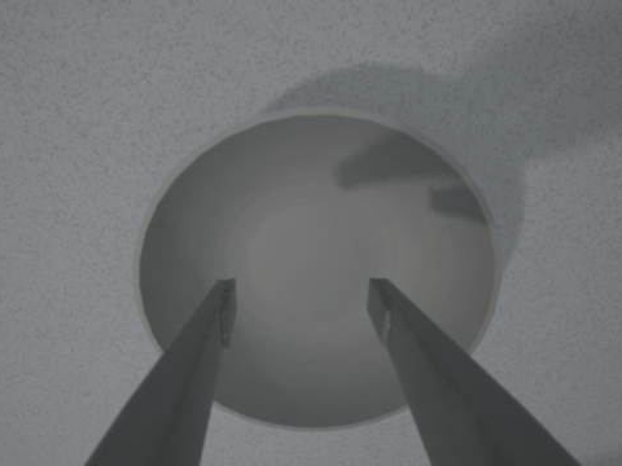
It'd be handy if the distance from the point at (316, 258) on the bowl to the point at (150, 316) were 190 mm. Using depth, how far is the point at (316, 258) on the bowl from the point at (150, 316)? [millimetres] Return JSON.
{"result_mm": 93}
